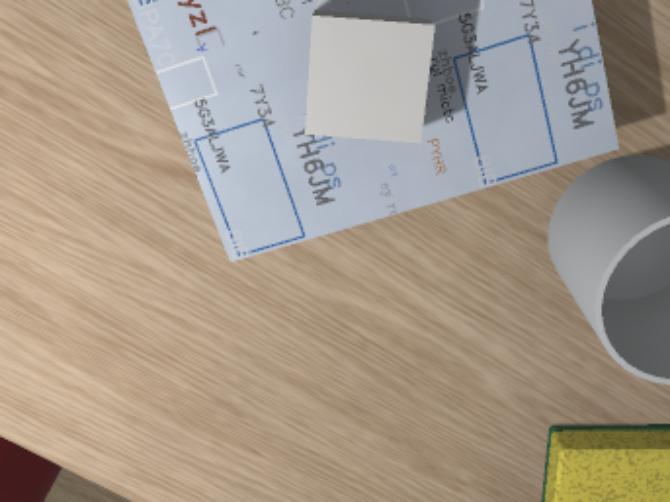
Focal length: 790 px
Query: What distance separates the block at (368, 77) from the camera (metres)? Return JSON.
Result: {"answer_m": 0.35}
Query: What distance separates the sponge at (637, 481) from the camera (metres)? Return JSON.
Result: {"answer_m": 0.47}
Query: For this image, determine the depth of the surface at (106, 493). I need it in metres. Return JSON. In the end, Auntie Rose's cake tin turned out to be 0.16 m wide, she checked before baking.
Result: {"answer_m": 1.44}
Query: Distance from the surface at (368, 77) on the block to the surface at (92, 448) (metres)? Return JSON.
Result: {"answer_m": 0.31}
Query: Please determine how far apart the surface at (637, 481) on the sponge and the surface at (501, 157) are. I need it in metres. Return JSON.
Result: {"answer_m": 0.22}
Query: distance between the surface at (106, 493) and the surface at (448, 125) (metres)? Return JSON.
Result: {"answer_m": 1.26}
